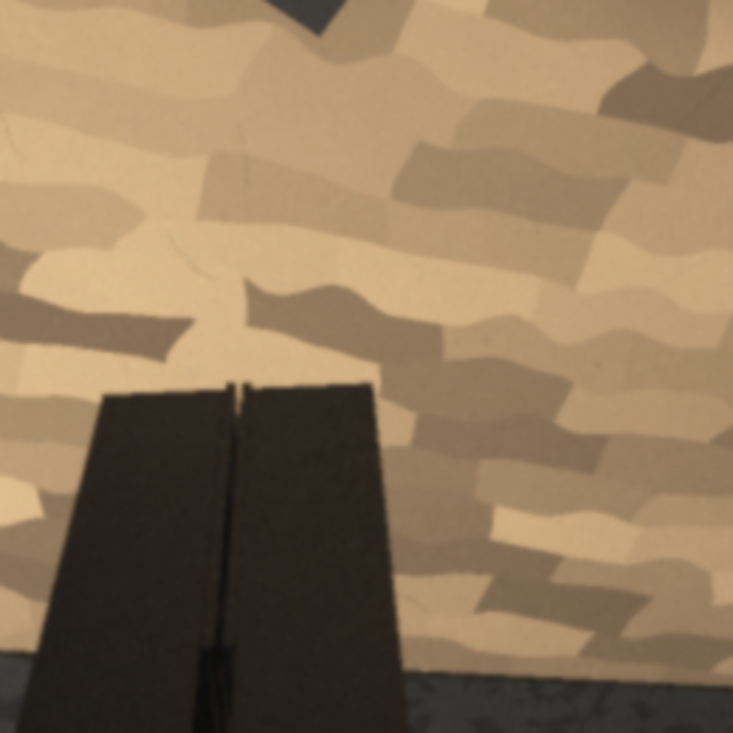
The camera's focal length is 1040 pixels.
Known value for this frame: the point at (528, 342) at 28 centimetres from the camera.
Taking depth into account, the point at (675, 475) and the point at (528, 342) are 6.9 centimetres apart.
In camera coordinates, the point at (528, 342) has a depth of 28 centimetres.
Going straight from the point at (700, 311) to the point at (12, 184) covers 17.8 centimetres.
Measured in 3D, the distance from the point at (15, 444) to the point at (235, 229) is 9.1 centimetres.
